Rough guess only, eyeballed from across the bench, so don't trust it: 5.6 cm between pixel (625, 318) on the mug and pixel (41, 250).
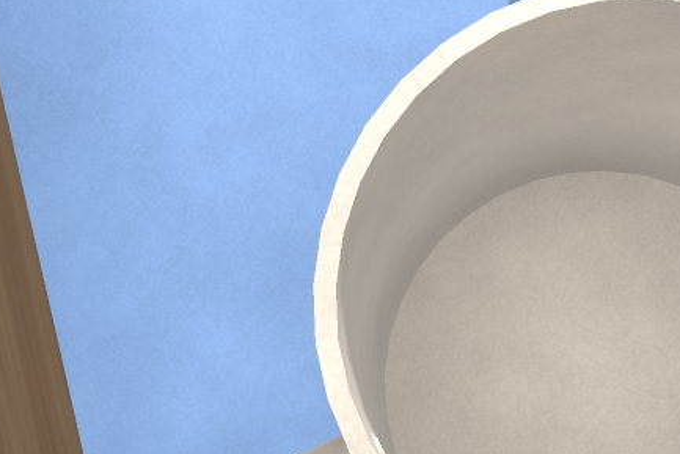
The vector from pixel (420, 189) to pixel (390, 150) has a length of 3.9 cm.
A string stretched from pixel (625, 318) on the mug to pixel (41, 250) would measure 11.4 cm.
